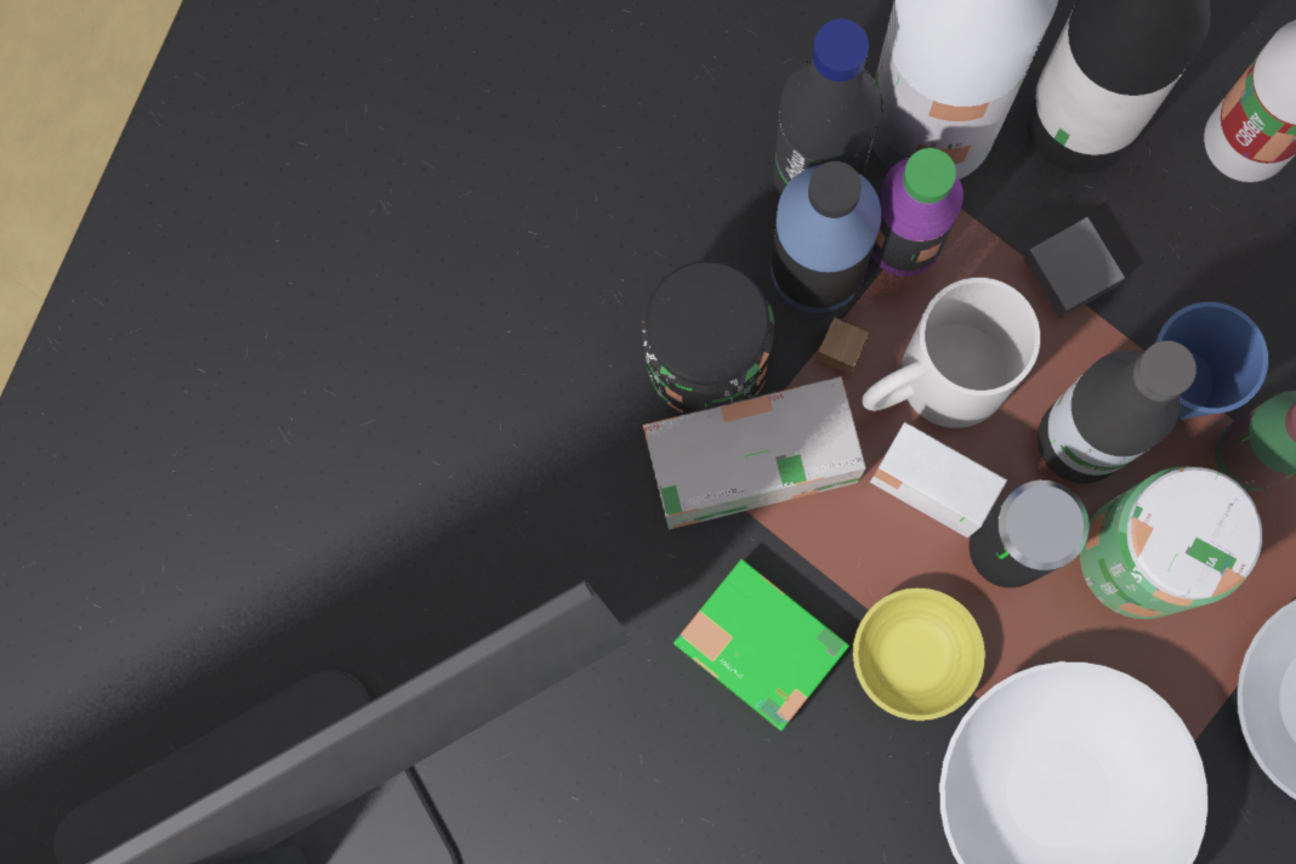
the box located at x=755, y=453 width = 7cm
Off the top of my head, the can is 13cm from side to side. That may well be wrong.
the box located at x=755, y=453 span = 13cm
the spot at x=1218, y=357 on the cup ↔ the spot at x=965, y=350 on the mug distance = 16cm
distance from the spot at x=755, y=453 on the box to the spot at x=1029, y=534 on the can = 18cm
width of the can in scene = 5cm
